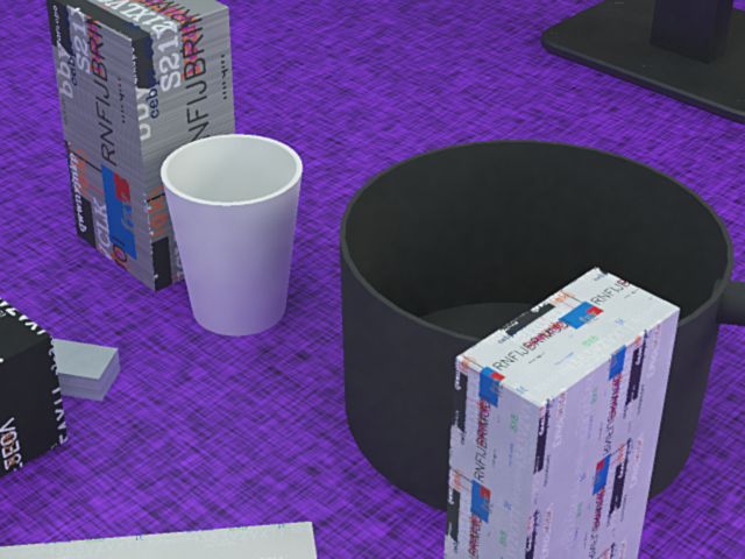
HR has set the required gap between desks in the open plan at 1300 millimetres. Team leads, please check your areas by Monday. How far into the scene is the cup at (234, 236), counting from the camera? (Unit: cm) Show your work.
Actual size ≈ 12.0 cm
Opposite edges: (223, 135), (267, 328)
Size in pixels = √((267 - 223)² + (328 - 135)²) = 198 px
Focal length ≈ 1370 px
Depth = focal length × actual size / size in pixels = 1370 × 12.0 / 198 = 83.0 cm
